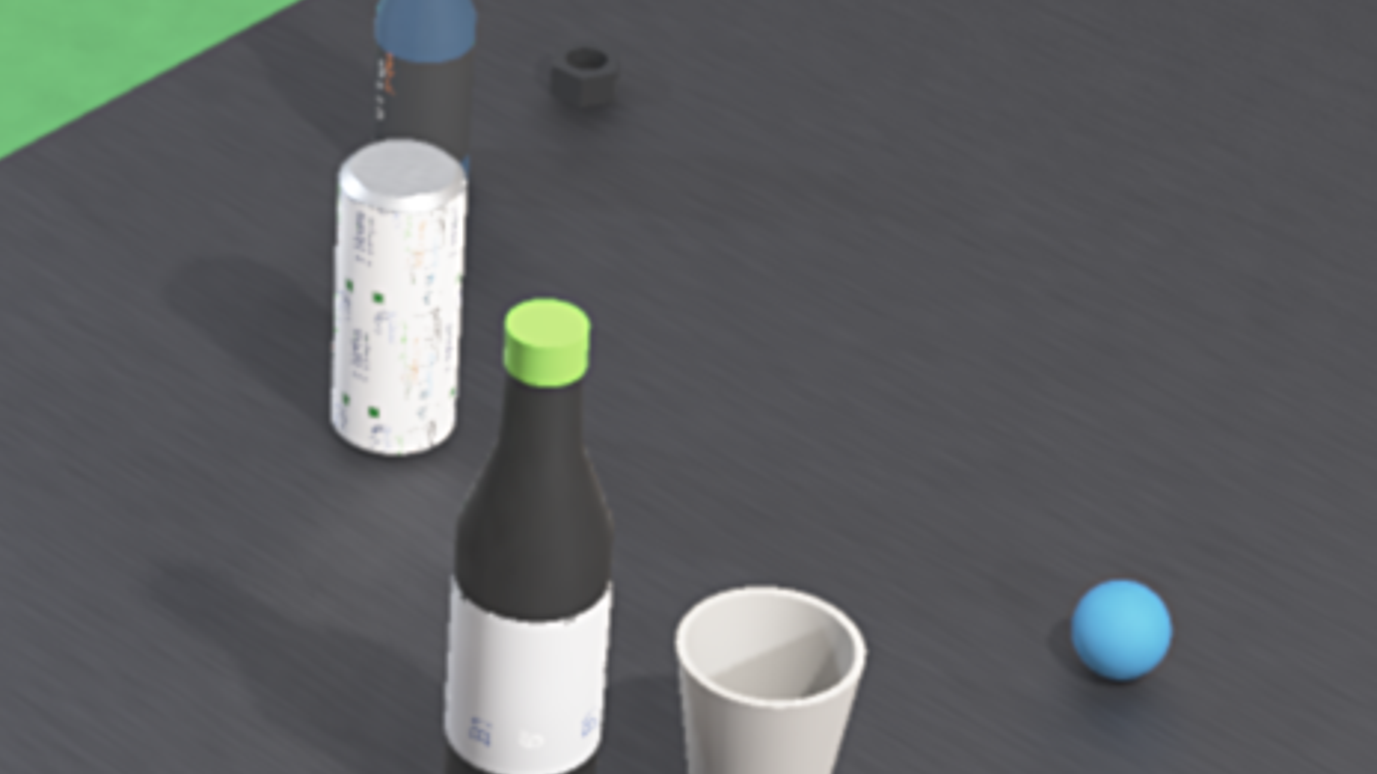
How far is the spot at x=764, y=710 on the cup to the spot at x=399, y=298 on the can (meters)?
roughly 0.29 meters
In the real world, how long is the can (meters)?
roughly 0.14 meters
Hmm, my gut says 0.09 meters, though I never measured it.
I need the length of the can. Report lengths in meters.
roughly 0.14 meters
